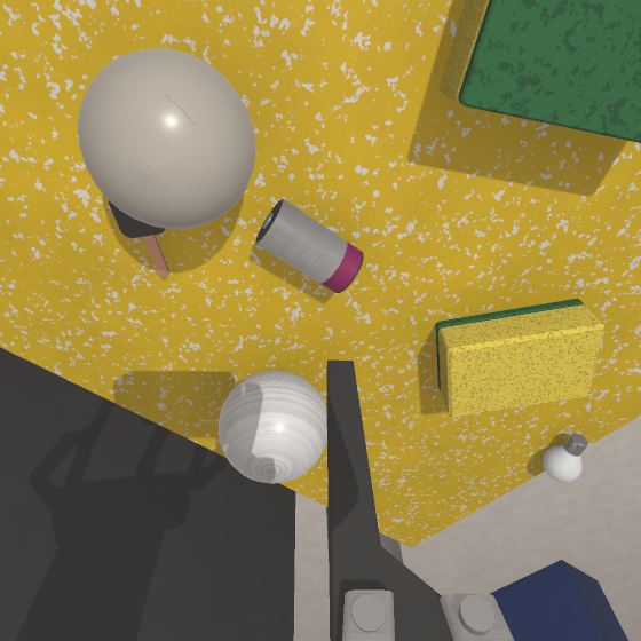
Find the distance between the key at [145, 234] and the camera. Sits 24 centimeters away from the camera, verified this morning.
24 centimeters
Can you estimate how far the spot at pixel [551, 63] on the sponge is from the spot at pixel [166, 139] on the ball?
About 14.5 centimeters
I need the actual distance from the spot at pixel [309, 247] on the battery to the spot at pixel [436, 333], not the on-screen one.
About 10.8 centimeters
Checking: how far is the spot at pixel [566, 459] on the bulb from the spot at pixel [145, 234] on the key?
About 32.5 centimeters
